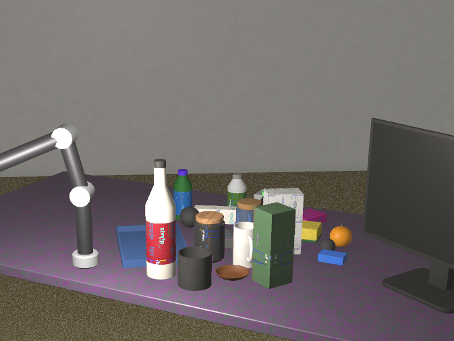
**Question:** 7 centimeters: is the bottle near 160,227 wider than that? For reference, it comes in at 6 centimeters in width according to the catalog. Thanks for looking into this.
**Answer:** No

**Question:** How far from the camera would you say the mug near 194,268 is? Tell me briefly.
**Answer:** 154 centimeters.

